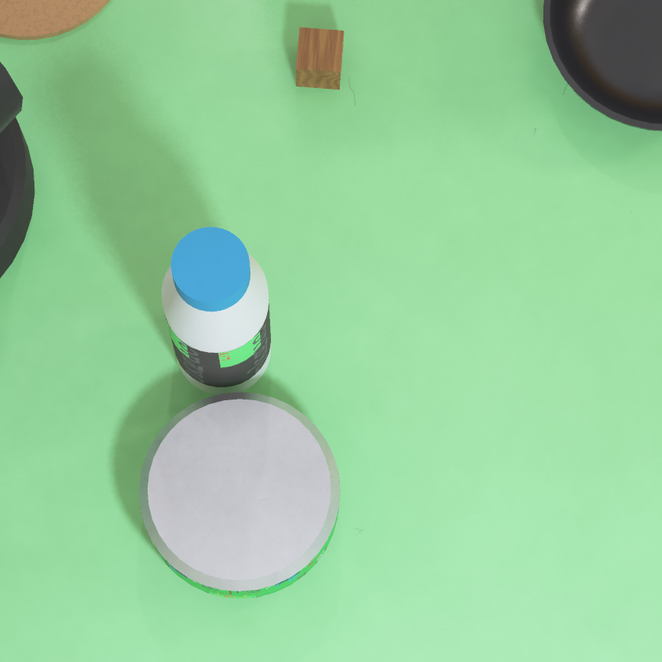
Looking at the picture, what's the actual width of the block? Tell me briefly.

0.8 inches or so.

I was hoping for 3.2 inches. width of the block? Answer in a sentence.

I'd estimate 0.8 inches.

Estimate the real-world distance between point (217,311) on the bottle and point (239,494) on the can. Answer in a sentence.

That's roughly 3.7 inches.

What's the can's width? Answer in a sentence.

It's about 3.3 inches across.

